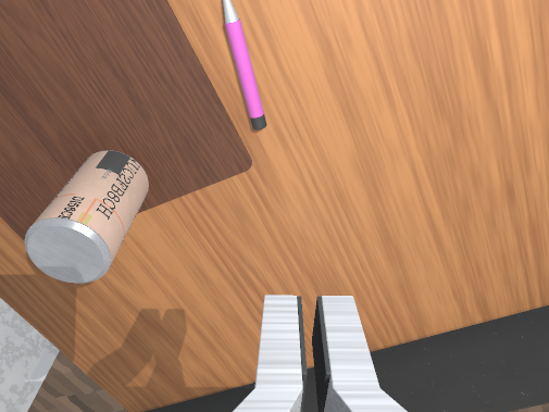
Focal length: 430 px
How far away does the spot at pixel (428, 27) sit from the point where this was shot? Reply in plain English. Roughly 0.356 metres from the viewpoint.
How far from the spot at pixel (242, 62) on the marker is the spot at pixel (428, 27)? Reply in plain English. I get 0.156 metres.
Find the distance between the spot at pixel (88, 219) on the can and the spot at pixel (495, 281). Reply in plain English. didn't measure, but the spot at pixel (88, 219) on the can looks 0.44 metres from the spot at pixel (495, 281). Around 0.446 metres.
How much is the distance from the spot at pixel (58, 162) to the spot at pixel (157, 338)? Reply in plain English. I'd say 0.27 metres.
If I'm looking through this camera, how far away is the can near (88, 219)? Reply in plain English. Its depth is about 0.336 metres.
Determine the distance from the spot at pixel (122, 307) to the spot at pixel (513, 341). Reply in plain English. 0.479 metres or so.
